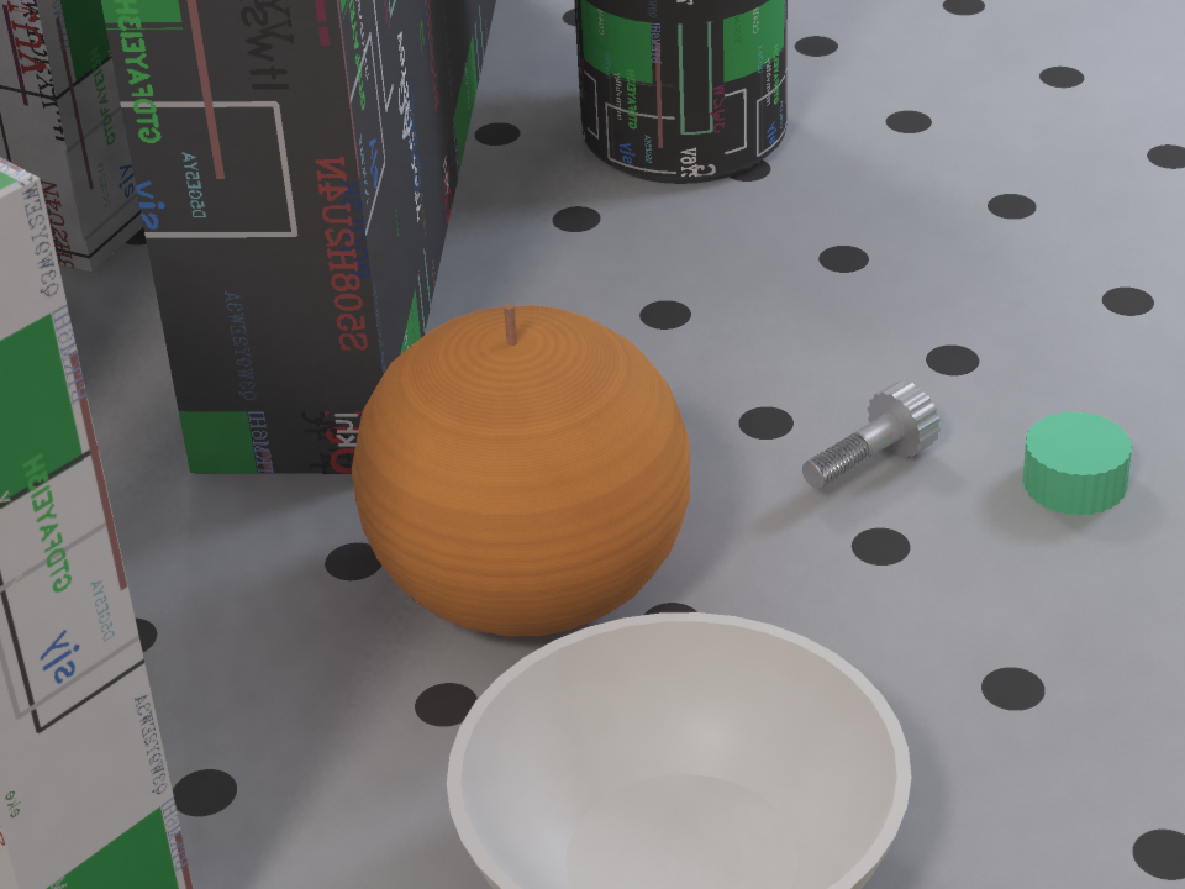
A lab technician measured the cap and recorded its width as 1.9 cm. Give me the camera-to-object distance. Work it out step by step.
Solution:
Real size = 1.9 cm (your figure)
Edge pixels: (1025, 458), (1128, 468)
Size in the image = √((1128 - 1025)² + (468 - 458)²) = 103 px
Focal length ≈ 2390 px
Depth = focal length · real size / size in the image = 2390 · 1.9 / 103 = 44.1 cm
